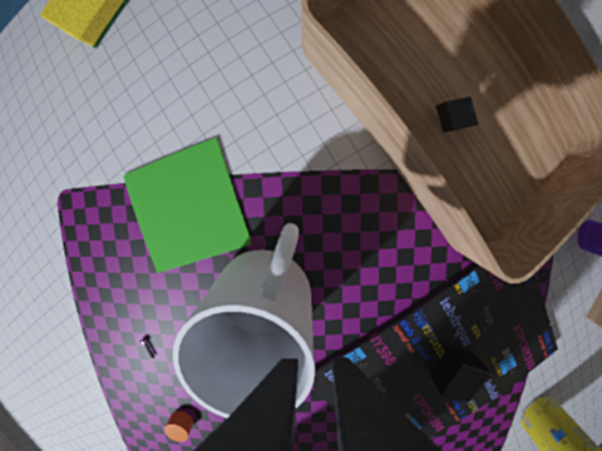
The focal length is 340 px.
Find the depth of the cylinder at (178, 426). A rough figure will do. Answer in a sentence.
Its depth is about 11 in.
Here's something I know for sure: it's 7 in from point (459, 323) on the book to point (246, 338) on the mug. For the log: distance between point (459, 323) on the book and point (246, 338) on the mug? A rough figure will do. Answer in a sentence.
It comes to 7 in.
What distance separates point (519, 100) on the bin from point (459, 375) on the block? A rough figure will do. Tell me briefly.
Straight line: 9 in.
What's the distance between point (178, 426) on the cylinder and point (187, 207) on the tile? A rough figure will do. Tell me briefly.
8 in
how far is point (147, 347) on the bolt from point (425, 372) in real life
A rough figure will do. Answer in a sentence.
I get 10 in.
